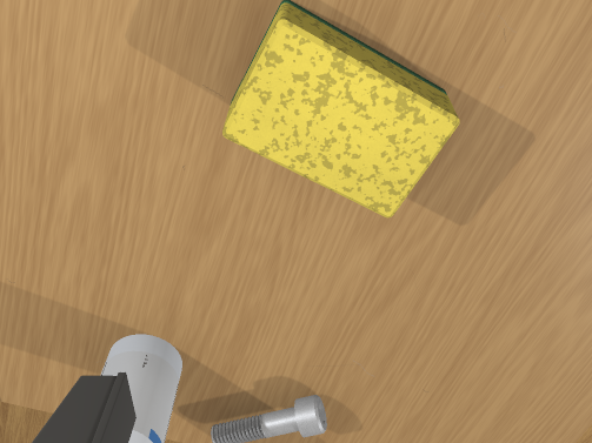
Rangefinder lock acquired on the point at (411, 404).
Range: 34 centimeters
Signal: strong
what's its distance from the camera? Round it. 34 centimeters
